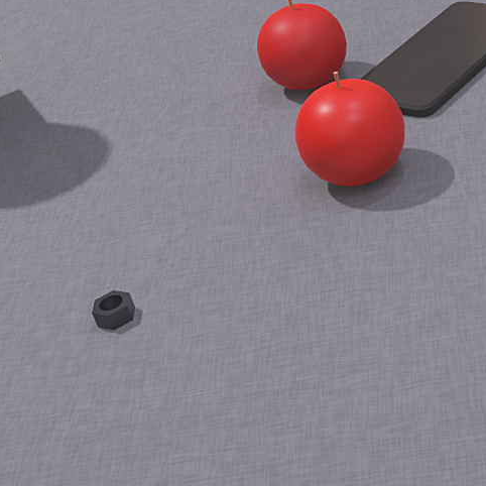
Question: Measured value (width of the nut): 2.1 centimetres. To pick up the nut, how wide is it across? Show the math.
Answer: Actual size ≈ 2.1 cm (given)
Answer: 2.1 cm
